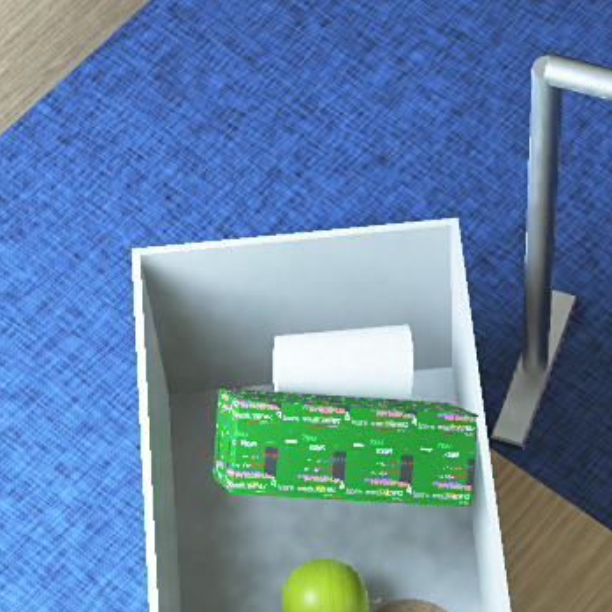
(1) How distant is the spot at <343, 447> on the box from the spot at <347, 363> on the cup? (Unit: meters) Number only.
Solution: 0.1
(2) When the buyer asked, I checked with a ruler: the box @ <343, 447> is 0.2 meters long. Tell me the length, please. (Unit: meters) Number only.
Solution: 0.2
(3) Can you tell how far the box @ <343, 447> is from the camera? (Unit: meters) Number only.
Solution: 1.9
